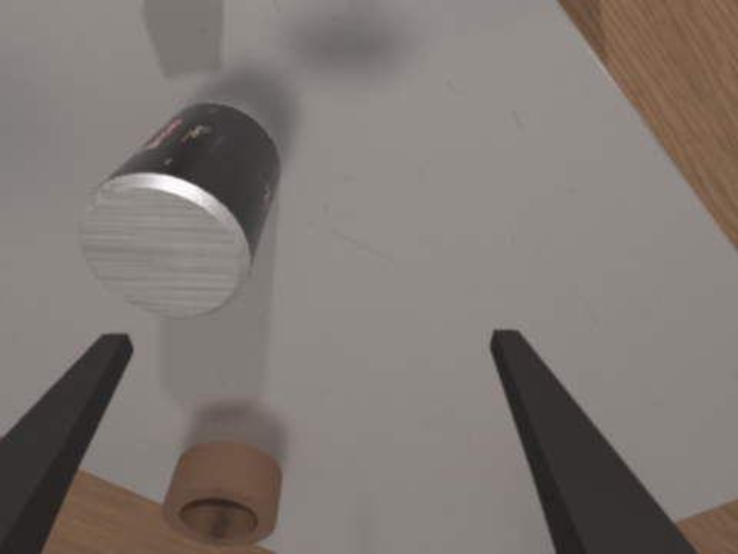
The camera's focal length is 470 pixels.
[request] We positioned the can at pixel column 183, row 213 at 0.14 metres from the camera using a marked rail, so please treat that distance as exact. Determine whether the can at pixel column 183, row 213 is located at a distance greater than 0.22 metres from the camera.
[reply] Nope.
